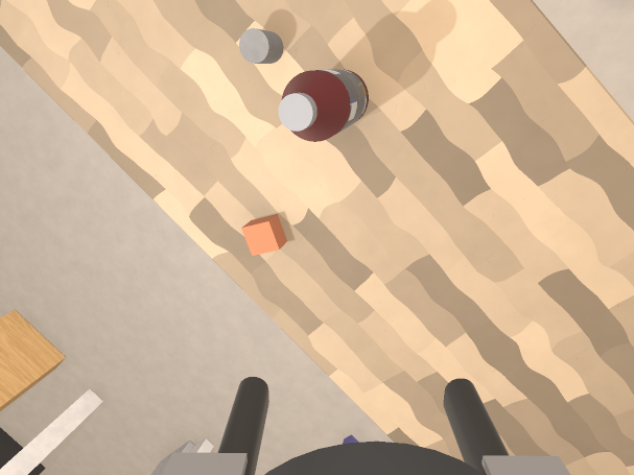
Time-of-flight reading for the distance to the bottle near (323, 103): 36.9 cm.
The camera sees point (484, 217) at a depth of 50.8 cm.
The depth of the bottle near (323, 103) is 36.9 cm.
